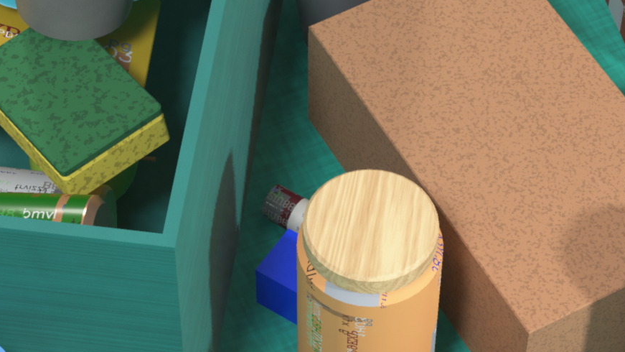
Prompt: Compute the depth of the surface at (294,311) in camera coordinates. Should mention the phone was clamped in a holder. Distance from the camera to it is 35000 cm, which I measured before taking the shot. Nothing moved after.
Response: 35000 cm can't be right. It looks like about 125.6 cm.

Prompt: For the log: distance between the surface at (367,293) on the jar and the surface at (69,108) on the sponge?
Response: approximately 18.5 cm

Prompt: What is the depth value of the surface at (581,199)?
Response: approximately 121 cm

